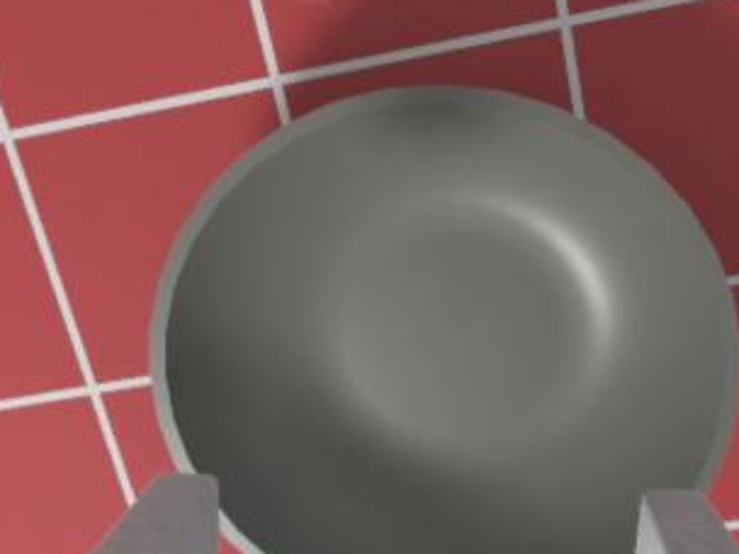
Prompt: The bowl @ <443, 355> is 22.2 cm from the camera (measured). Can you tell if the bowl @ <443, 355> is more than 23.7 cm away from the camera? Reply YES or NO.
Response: NO

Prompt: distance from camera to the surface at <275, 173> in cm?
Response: 19.3

